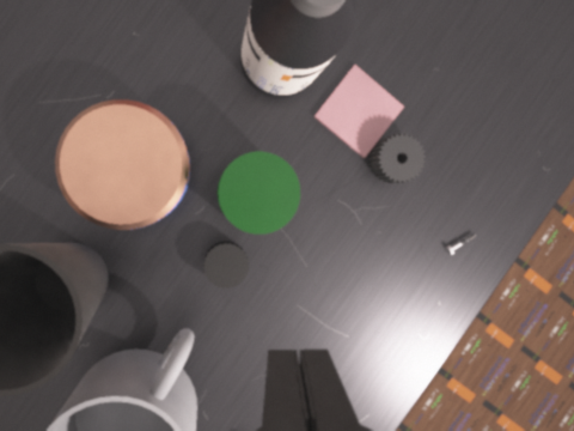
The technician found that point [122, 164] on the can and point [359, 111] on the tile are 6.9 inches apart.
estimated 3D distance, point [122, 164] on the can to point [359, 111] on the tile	6.9 inches
